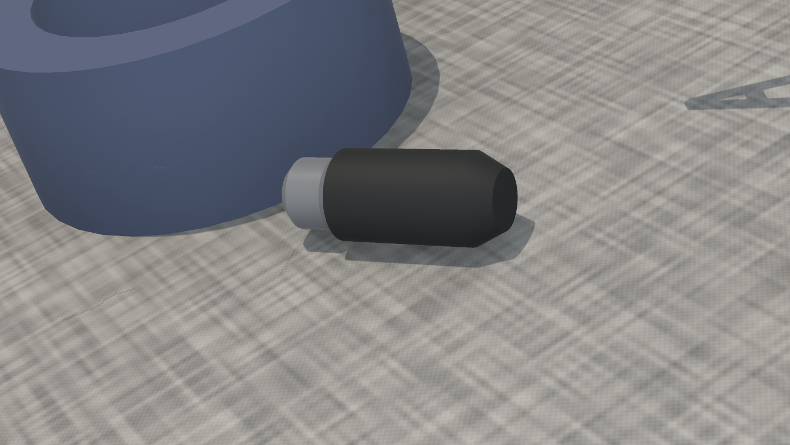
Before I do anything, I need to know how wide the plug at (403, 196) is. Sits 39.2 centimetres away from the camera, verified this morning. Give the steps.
Depth ≈ 39.2 cm (your figure)
Edge pixels: (398, 243), (400, 148)
Size in pixels = √((400 - 398)² + (243 - 148)²) = 95 px
Focal length ≈ 1380 px
Real size = depth × size in pixels / focal length = 39.2 × 95 / 1380 = 2.7 cm
